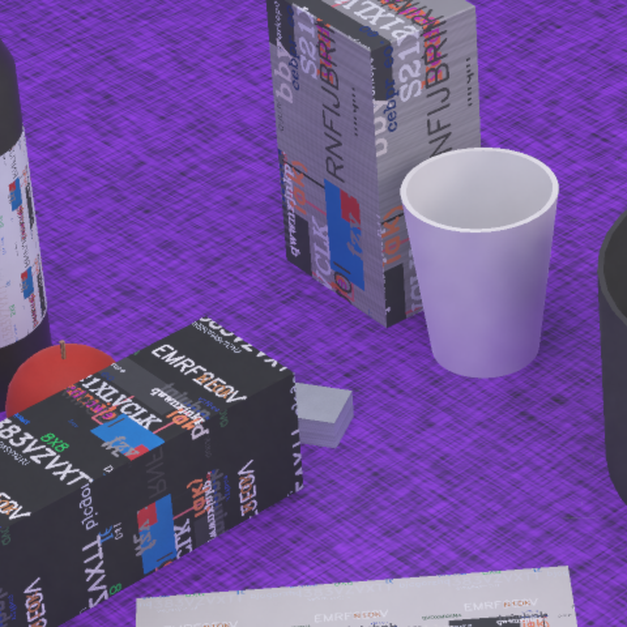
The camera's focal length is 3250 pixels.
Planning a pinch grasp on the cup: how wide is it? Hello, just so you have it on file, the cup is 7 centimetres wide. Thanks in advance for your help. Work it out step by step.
Actual span = 7.0 cm, as given
So the width is 7.0 cm.
